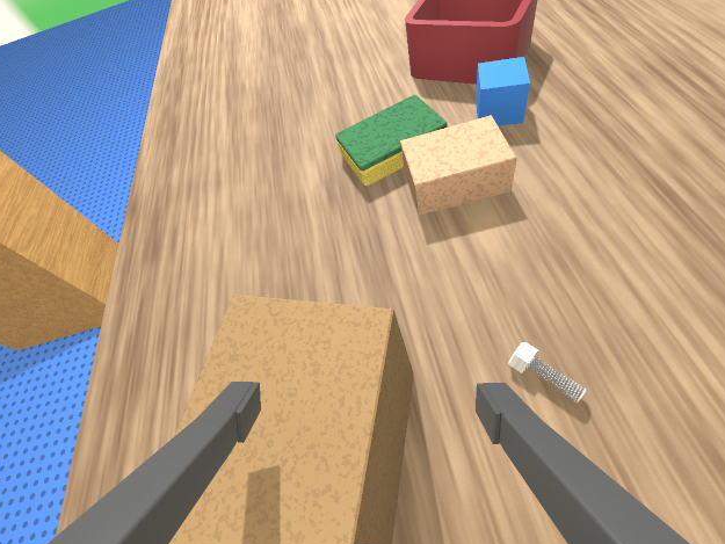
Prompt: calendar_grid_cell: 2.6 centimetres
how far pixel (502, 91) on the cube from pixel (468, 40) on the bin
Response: 7.5 centimetres

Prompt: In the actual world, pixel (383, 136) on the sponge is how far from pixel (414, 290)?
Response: 14.5 centimetres

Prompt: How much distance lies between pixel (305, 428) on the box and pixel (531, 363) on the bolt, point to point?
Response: 14.1 centimetres

